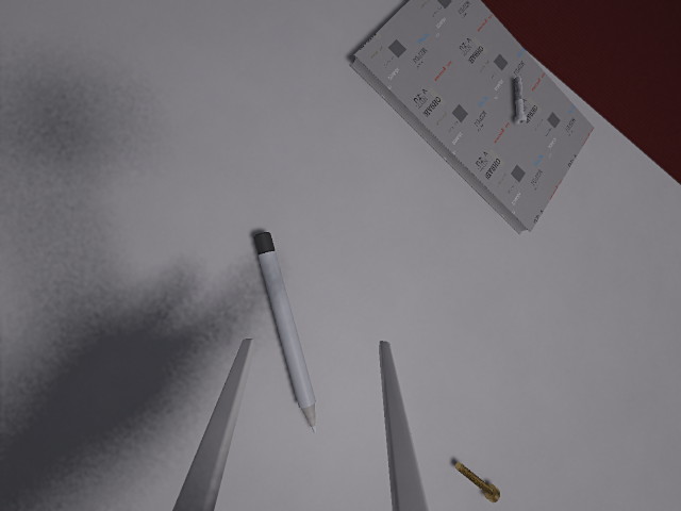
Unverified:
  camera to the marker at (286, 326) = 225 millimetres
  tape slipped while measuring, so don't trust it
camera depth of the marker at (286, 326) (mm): 224
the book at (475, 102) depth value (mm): 293
